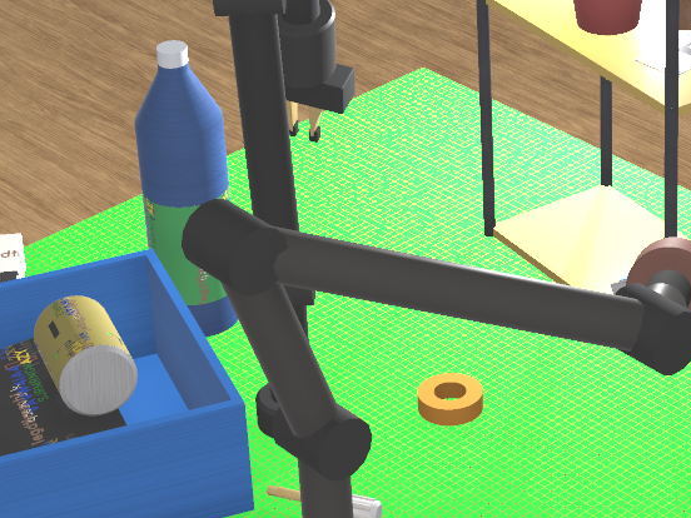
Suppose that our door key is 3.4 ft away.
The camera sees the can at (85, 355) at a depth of 8 ft.
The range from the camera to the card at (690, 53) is 8.5 ft.
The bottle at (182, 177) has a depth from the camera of 8.6 ft.
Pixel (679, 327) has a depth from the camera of 7.3 ft.
